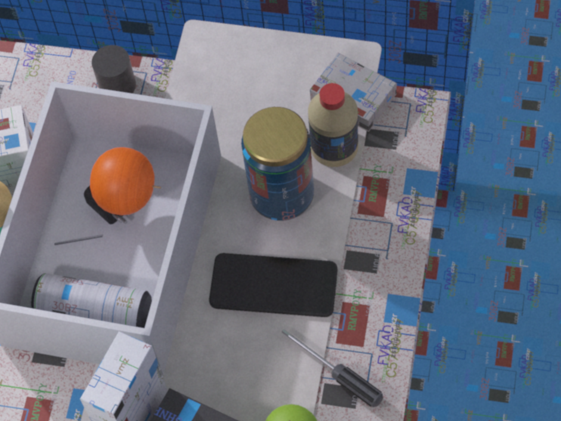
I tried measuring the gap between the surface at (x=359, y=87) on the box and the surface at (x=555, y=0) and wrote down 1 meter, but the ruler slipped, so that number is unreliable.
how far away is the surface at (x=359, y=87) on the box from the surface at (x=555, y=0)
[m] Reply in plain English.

Going straight from the surface at (x=359, y=87) on the box to the surface at (x=555, y=0) covers 1.23 meters.

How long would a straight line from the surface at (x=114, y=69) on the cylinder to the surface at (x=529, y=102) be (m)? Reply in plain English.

Going straight from the surface at (x=114, y=69) on the cylinder to the surface at (x=529, y=102) covers 1.21 meters.

